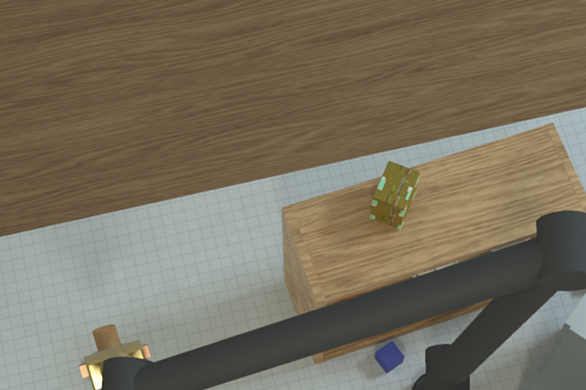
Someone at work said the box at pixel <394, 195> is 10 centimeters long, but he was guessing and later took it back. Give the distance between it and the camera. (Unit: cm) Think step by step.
Actual size ≈ 8.9 cm
Opposite edges: (383, 222), (405, 167)
Size in the image = √((405 − 383)² + (222 − 167)²) = 59 px
Focal length ≈ 1260 px
Distance from the camera = focal length × actual size ÷ size in the image = 1260 × 8.9 ÷ 59 = 190.1 cm
